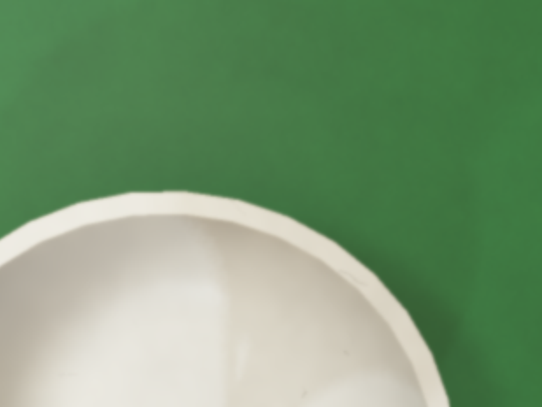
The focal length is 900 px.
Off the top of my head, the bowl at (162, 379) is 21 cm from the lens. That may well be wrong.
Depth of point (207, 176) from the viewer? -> 15.1 cm, roughly.
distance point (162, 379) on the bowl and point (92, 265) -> I get 2.5 cm.
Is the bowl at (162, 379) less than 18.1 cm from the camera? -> Yes.
